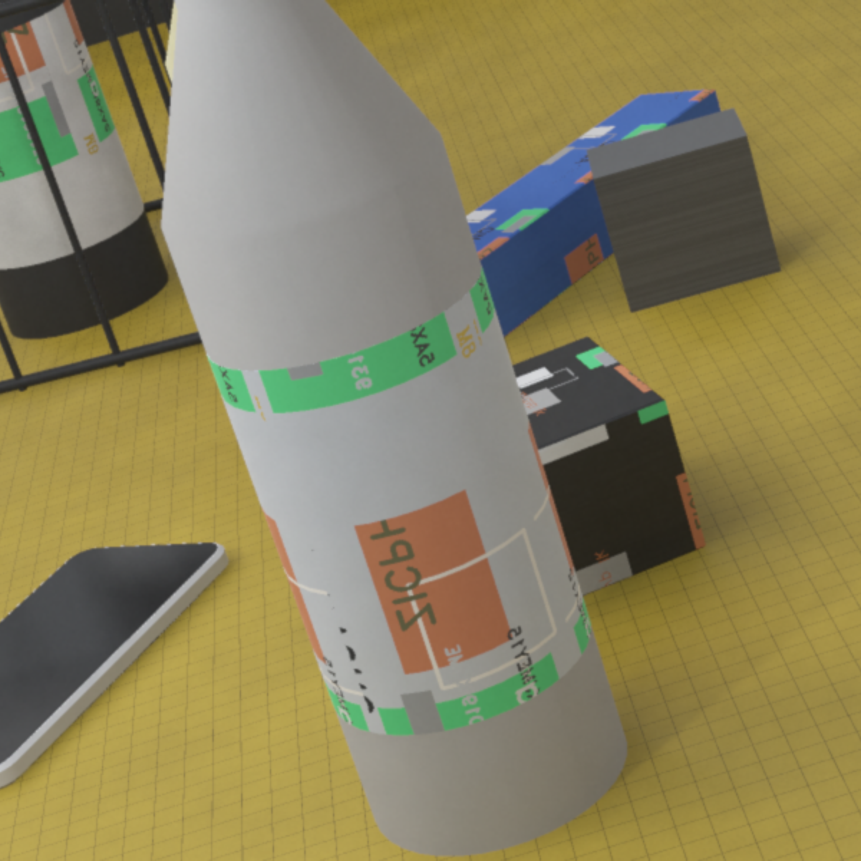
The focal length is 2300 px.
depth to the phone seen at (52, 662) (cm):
80.1
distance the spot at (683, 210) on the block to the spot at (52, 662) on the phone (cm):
32.9
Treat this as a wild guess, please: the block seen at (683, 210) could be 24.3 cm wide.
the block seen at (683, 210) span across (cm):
6.5
